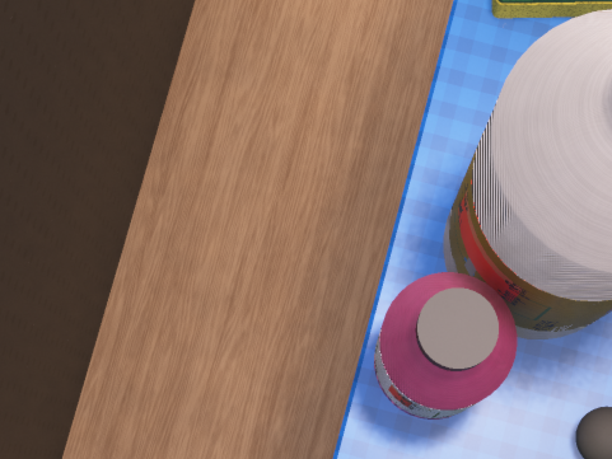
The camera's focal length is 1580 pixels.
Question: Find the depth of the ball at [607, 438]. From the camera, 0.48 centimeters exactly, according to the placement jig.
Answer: It looks closer to 69.8 centimeters, so I'd double-check that 0.48 centimeters.

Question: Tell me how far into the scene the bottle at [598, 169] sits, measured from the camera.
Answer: 47.1 centimeters

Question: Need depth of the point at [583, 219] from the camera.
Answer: 48.9 centimeters

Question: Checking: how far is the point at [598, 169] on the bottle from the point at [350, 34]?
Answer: 119.1 centimeters

